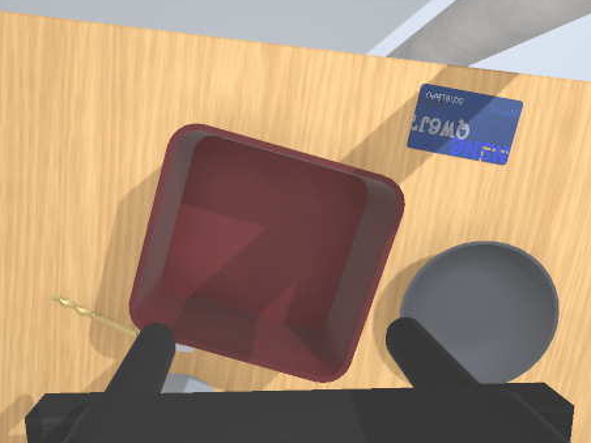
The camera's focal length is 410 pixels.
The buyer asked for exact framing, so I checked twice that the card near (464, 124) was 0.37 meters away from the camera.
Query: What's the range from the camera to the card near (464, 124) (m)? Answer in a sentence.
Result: The distance between the lens and the card near (464, 124) is 0.37 meters.
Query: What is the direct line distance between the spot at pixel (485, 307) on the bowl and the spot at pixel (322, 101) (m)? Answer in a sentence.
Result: The Euclidean distance from the spot at pixel (485, 307) on the bowl to the spot at pixel (322, 101) measures 0.236 meters.
